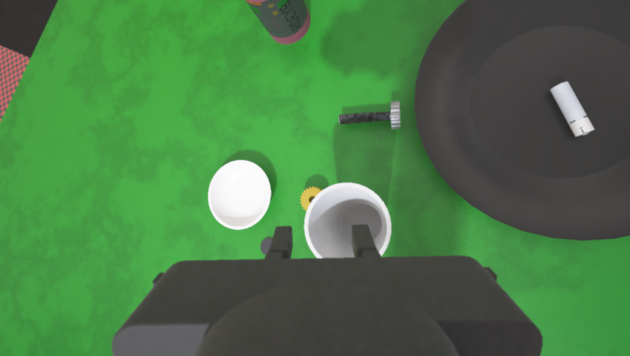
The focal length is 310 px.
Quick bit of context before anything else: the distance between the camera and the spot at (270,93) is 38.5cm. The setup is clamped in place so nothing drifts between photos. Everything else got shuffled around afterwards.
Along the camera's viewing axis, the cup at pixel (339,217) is 32.1cm out.
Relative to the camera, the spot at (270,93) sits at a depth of 38.5cm.
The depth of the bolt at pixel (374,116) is 32.8cm.
